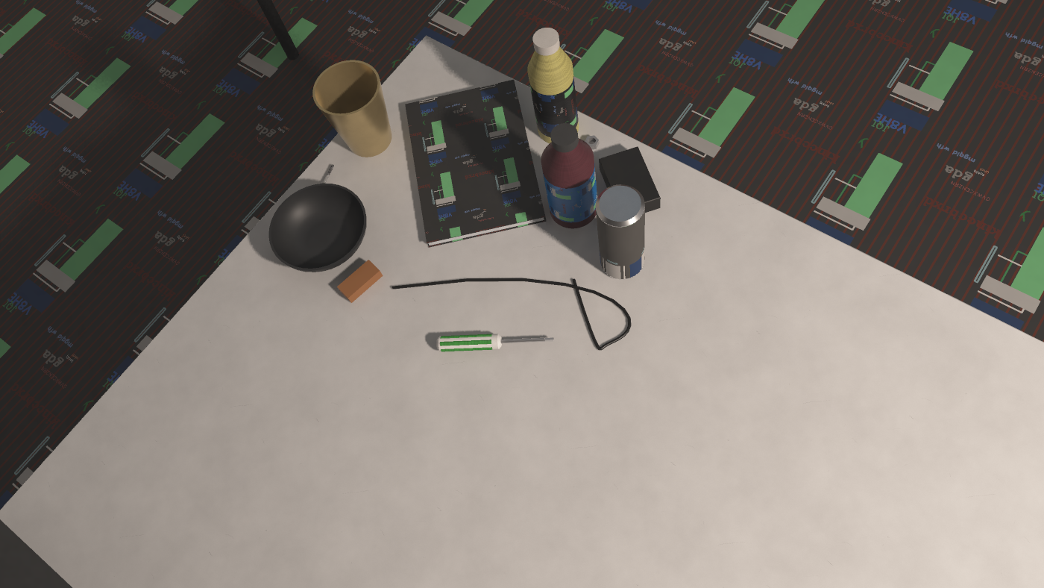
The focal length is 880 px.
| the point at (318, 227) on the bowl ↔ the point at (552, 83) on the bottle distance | 35 centimetres |
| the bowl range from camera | 113 centimetres |
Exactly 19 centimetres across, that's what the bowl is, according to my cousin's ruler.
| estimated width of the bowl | 19 centimetres |
